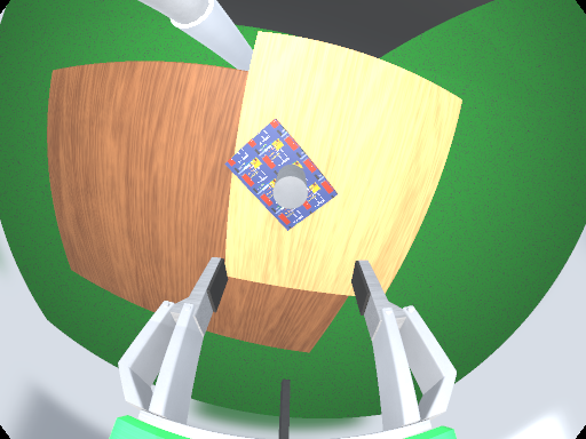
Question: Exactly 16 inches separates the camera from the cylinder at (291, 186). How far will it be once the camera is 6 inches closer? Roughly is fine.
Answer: That would be 10 inches.

